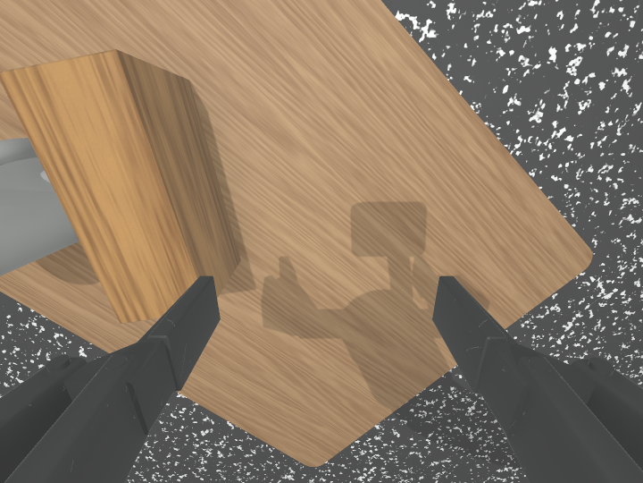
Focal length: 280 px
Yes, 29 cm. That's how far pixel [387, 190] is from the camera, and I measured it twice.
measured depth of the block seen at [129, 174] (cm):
18.6
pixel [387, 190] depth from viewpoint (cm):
29
